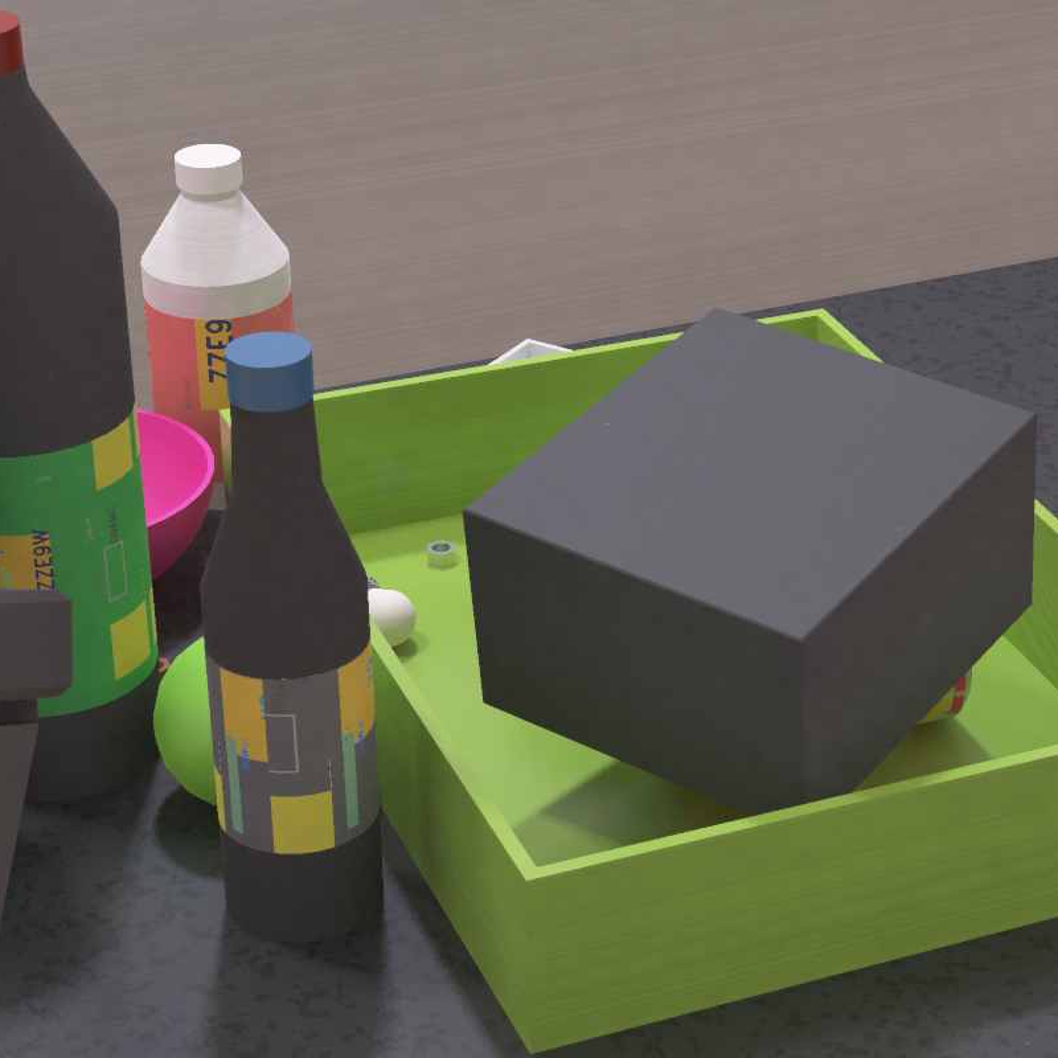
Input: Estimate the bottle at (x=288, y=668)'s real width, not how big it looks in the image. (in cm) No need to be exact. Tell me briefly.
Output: The true width of the bottle at (x=288, y=668) is 6 centimetres.
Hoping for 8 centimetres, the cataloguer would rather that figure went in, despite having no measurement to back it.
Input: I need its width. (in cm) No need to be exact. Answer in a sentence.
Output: The span of the bottle at (x=288, y=668) from edge to edge is 6 centimetres.
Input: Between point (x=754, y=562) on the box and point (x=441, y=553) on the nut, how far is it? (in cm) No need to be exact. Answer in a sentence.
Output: A string stretched from point (x=441, y=553) on the nut to point (x=754, y=562) on the box would measure 31 centimetres.
